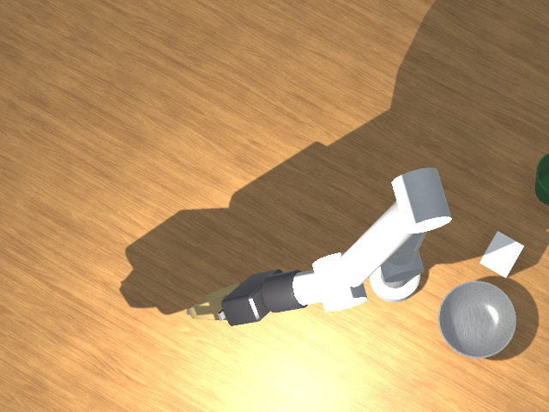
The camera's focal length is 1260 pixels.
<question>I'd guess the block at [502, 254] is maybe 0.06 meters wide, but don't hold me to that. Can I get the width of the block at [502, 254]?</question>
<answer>Approx. 0.05 meters</answer>
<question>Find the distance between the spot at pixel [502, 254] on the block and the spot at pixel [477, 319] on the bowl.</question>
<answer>Approx. 0.13 meters</answer>
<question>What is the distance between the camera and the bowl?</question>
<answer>Approx. 2.26 meters</answer>
